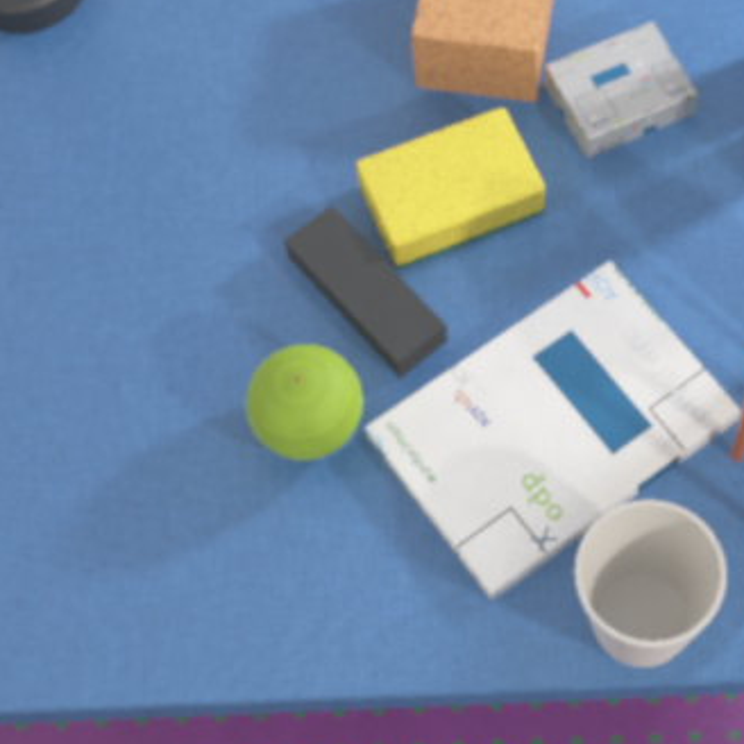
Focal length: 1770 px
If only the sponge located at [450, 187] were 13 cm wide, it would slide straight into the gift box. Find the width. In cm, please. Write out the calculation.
Depth: about 124.7 cm
Edge pixels: (431, 135), (471, 238)
Span in pixels = sqrt((471 - 431)^2 + (238 - 135)^2) = 110 px
True span = depth * span in pixels / focal length = 124.7 * 110 / 1770 = 7.7 cm
